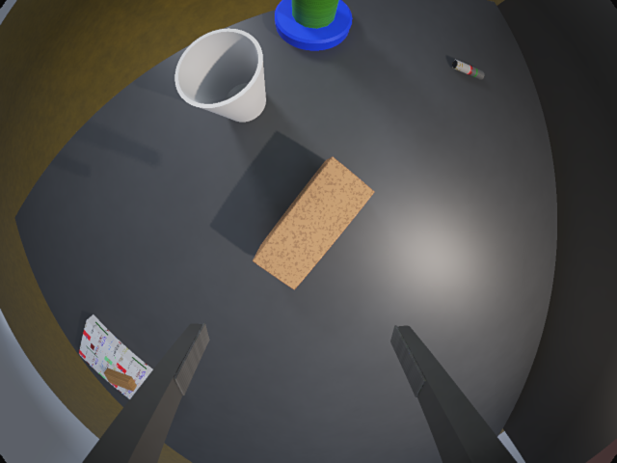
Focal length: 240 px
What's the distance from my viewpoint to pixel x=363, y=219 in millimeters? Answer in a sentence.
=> Measured from the camera, pixel x=363, y=219 is 268 millimeters away.
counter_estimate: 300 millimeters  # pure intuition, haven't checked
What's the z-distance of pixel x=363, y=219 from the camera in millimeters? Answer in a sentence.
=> Seen from the camera, pixel x=363, y=219 lies at a depth of 268 millimeters.
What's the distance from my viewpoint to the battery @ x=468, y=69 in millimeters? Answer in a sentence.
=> The range from the camera to the battery @ x=468, y=69 is 212 millimeters.
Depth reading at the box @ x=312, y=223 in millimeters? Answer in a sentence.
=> The distance from the camera to the box @ x=312, y=223 is 211 millimeters.
